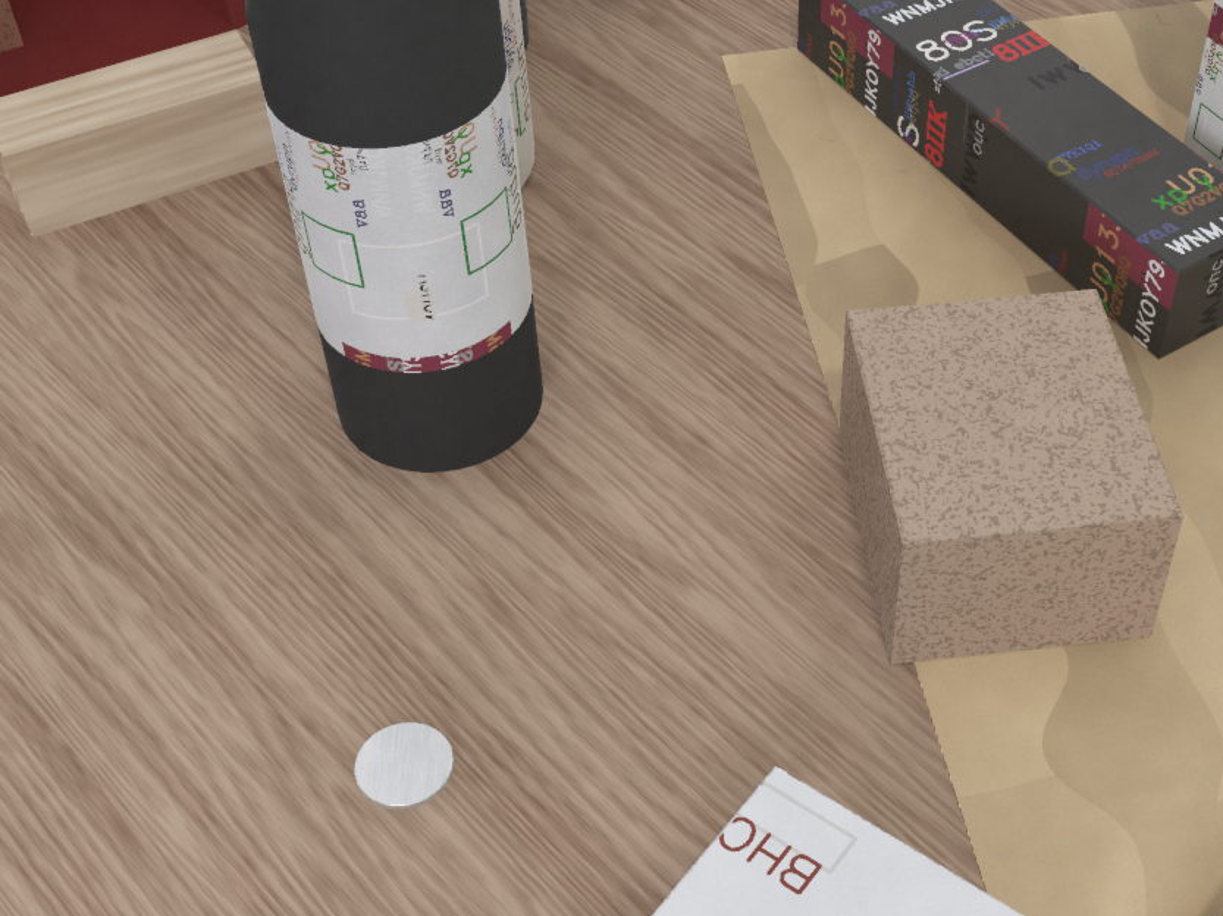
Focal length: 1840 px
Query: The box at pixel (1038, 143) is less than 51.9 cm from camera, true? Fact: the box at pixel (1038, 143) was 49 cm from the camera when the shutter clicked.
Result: yes
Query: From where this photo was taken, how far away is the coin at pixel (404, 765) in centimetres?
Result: 39.2
